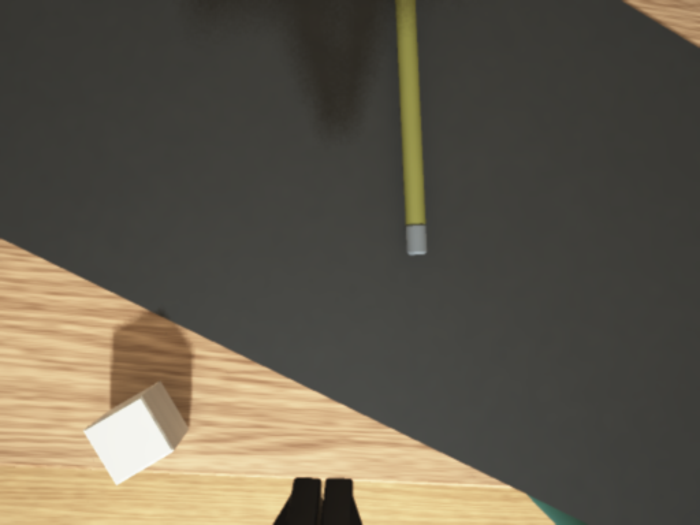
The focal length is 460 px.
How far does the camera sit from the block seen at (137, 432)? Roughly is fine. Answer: 16 centimetres
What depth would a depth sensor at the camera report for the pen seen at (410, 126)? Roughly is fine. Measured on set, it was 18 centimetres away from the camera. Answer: 18 centimetres
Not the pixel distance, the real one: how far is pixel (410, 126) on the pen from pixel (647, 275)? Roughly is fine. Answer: 12 centimetres
